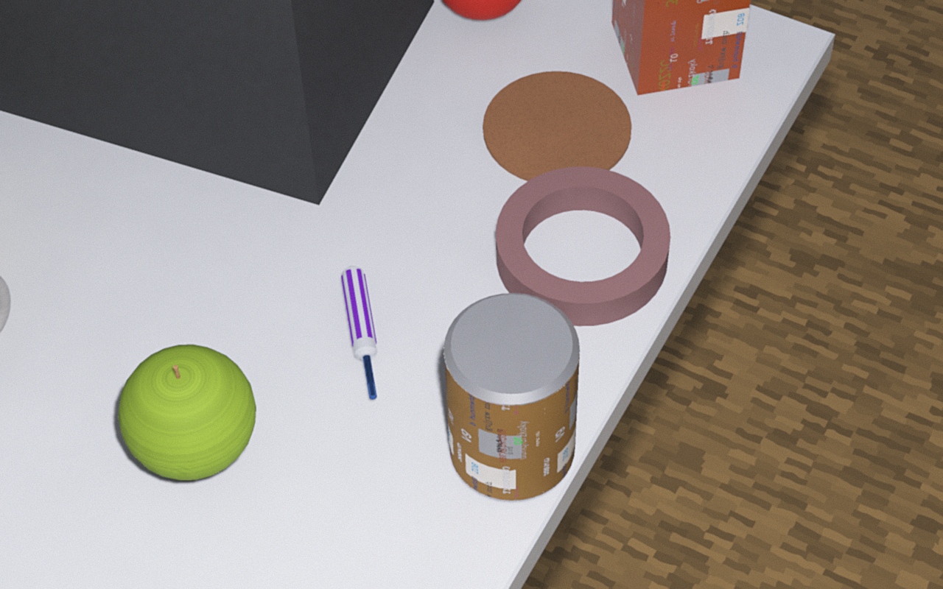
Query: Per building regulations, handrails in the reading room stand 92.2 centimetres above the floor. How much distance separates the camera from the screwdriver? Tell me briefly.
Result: 111.8 centimetres, roughly.
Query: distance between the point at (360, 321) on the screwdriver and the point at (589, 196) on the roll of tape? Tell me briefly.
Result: Around 17.3 centimetres.
